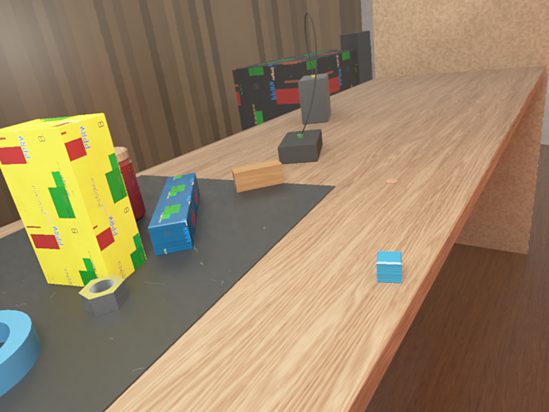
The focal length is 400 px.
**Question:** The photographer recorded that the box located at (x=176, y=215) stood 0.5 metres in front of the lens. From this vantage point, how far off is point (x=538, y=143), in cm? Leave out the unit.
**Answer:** 160.8

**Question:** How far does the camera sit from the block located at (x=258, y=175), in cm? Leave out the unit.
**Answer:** 66.3

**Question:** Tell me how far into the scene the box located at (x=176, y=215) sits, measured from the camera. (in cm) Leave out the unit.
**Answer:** 50

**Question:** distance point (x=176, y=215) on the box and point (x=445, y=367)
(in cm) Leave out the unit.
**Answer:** 114.2

